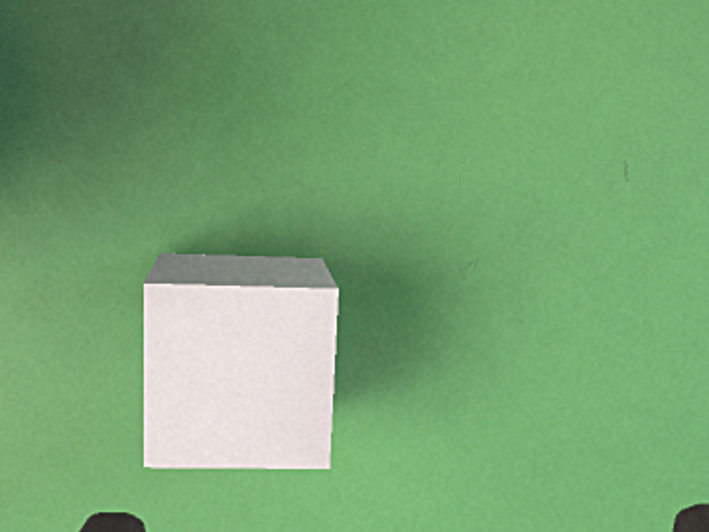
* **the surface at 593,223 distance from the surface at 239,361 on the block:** 8.6 cm
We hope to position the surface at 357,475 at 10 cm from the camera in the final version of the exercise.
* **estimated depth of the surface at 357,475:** 20.6 cm
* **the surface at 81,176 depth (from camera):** 18.8 cm
